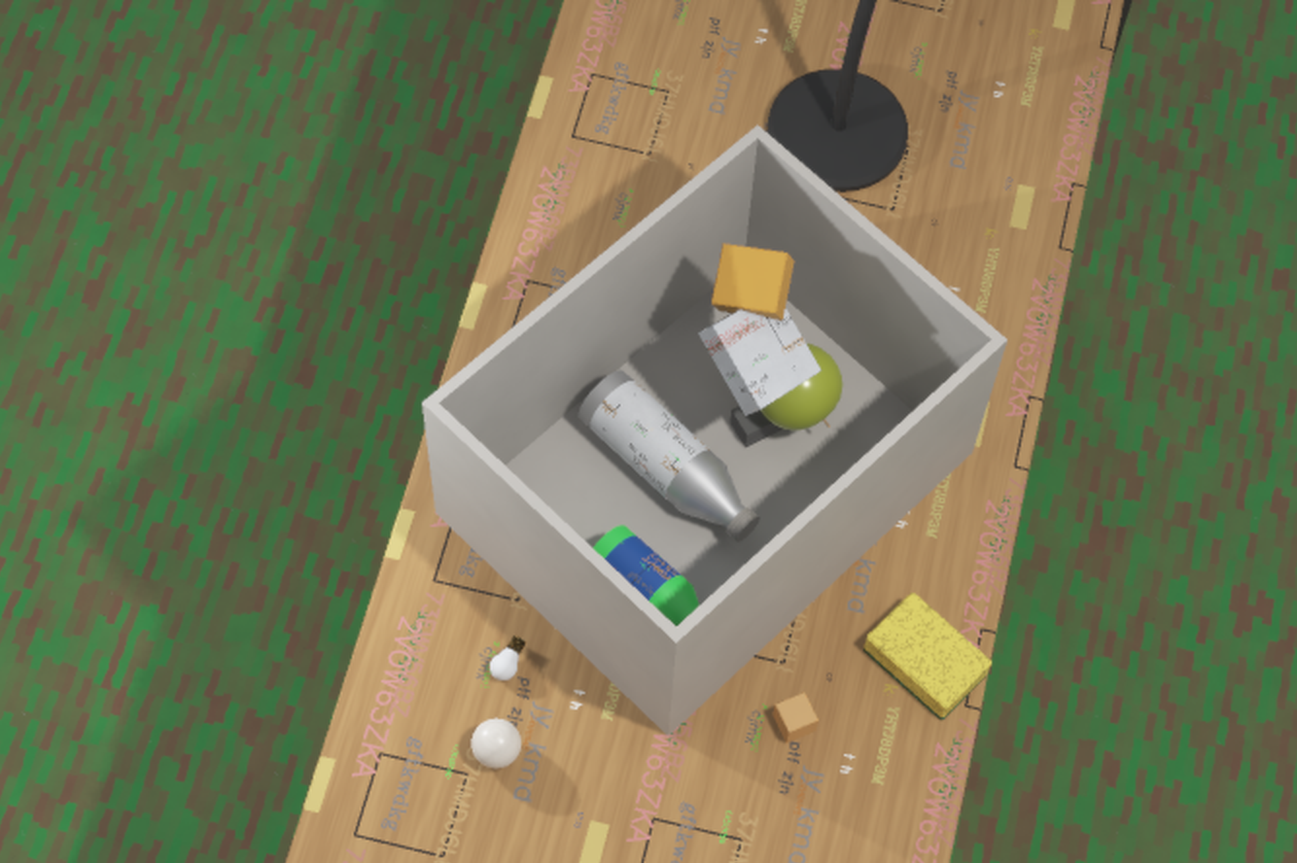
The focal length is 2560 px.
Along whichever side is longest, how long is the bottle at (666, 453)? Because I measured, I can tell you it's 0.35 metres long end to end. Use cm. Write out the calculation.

Actual span = 35.0 cm (from the question)
Answer: 35.0 cm
